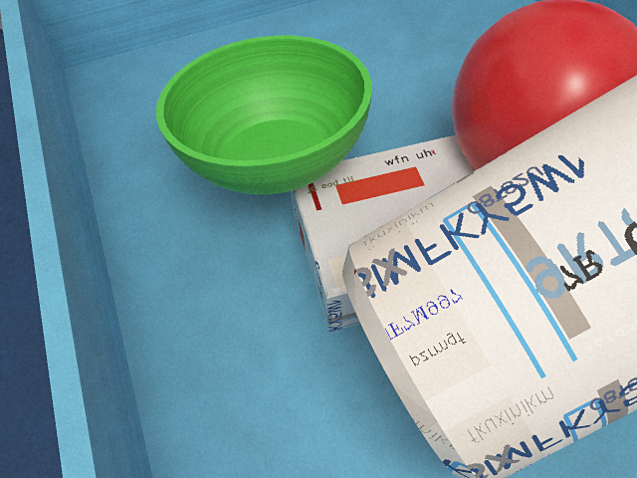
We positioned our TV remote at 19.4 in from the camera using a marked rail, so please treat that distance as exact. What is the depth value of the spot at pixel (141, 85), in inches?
14.2 in.
